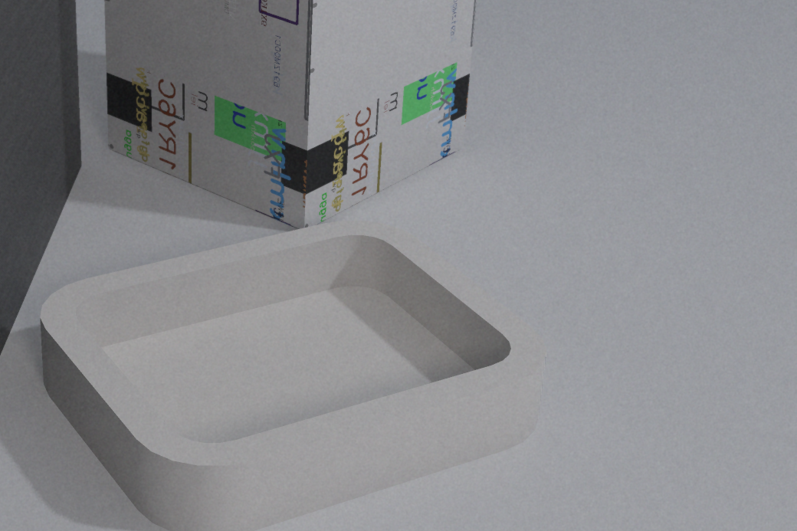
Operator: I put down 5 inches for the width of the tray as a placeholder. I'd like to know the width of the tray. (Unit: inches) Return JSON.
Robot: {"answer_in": 4}
